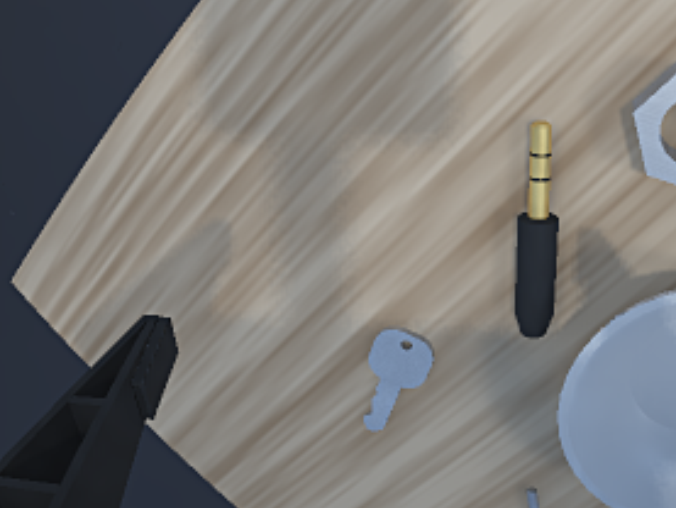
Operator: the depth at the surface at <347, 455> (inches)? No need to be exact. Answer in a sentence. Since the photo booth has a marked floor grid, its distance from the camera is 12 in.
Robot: The depth is 12 in.
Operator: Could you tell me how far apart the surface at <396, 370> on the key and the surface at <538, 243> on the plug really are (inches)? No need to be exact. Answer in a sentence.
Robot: I get 3 in.
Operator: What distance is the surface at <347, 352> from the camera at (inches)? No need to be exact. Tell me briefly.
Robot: 11 in.
